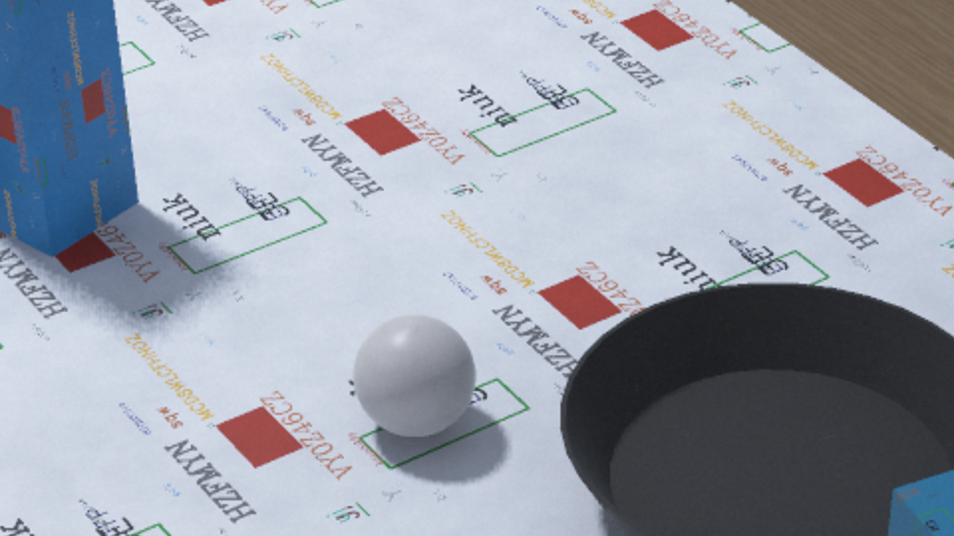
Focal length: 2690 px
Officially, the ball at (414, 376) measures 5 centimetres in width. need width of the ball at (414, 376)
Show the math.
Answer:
Actual size ≈ 5.0 cm (given)
No estimate is needed, so the answer is 5.0 cm.
